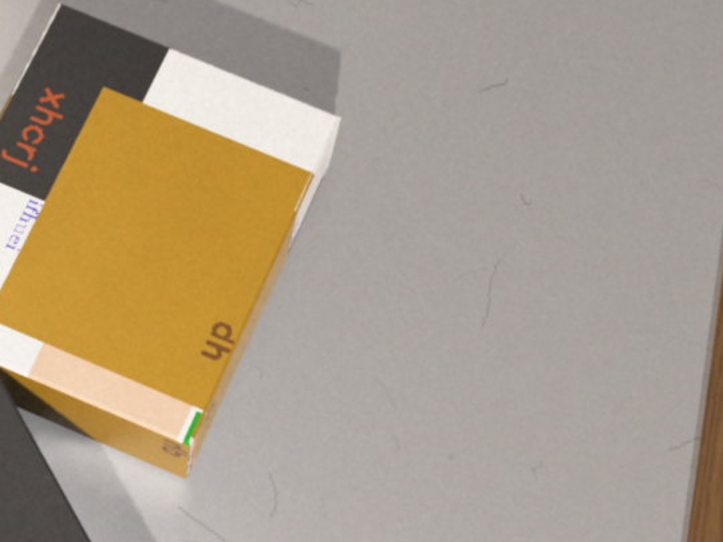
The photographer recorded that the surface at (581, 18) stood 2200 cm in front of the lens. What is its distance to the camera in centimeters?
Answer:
I think there's been a mix-up: it looks like 51 cm, not 2200 cm.
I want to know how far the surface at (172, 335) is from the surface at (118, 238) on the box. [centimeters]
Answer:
around 2.7 cm
